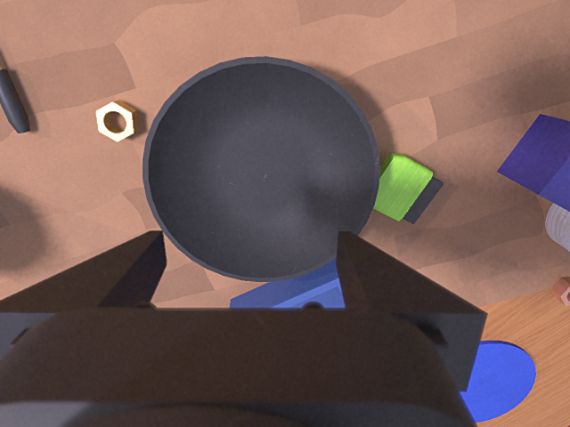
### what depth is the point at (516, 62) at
0.217 m

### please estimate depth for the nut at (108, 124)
0.216 m

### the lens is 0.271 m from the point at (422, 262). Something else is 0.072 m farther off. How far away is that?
0.343 m

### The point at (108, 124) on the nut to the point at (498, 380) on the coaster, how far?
0.362 m

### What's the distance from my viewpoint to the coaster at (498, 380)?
0.322 m

